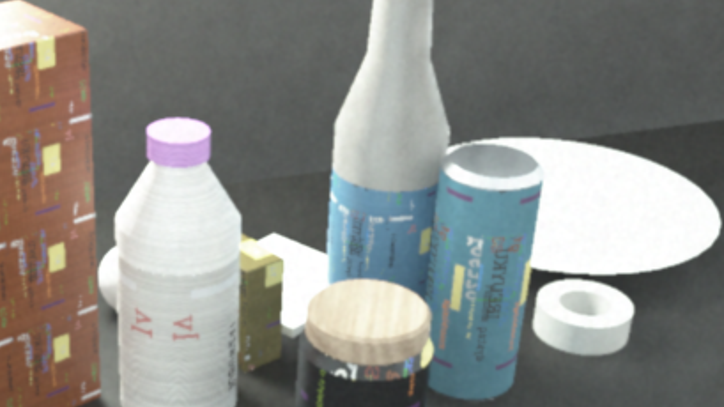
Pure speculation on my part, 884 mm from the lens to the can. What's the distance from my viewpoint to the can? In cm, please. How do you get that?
True size ≈ 5.1 cm
Edges: (430, 265), (528, 280)
Size in pixels = √((528 − 430)² + (280 − 265)²) = 99 px
Focal length ≈ 1330 px
Distance = focal length × true size / size in pixels = 1330 × 5.1 / 99 = 68.5 cm
